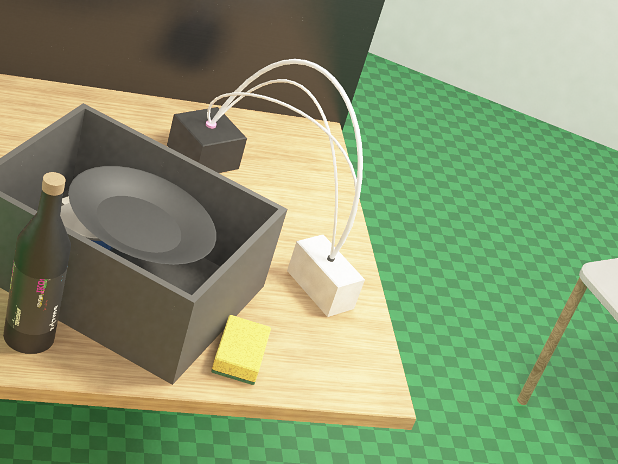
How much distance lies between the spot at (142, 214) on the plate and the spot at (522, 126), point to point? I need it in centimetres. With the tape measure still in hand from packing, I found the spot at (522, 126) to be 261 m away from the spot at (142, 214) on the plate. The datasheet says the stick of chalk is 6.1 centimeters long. About 261 centimeters, going by the photo. Is 261 m a typo?
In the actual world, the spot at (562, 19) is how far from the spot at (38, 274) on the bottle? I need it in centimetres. Around 285 centimeters
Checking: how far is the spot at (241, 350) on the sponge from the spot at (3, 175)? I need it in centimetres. Around 46 centimeters
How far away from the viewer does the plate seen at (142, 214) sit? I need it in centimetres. Around 196 centimeters
